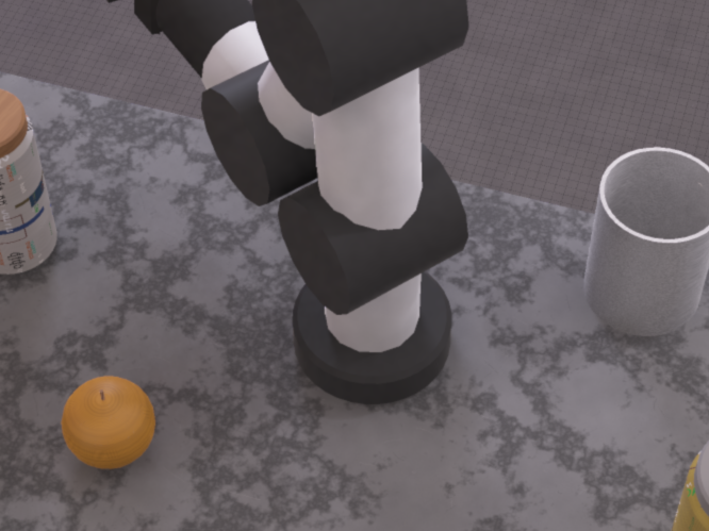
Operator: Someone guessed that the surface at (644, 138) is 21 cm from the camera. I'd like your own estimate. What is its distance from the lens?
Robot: Estimated at 263.3 cm.
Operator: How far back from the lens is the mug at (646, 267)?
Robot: 120.6 cm, roughly.
